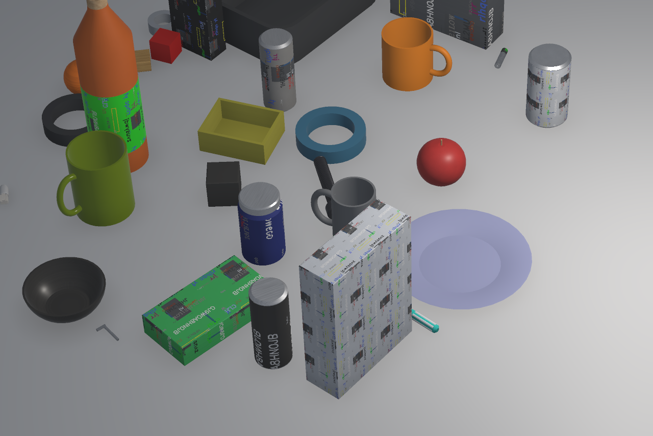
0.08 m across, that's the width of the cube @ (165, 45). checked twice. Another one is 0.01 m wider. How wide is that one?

0.09 m

